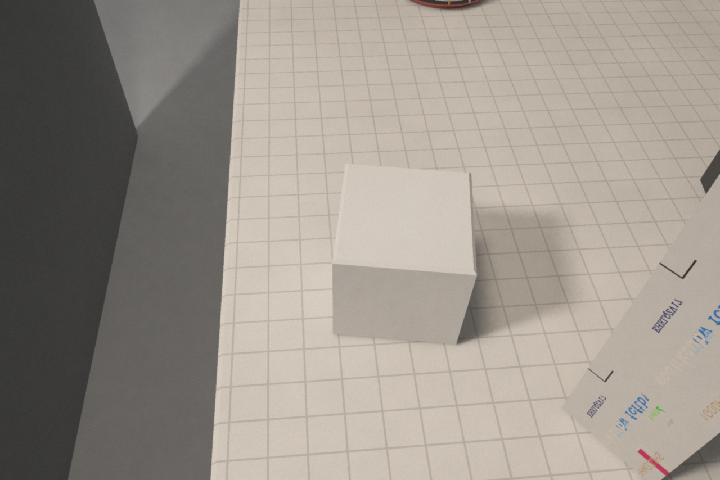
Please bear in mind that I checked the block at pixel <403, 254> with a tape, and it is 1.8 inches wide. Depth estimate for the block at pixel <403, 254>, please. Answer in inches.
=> approximately 7.8 inches
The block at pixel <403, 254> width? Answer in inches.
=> 1.8 inches
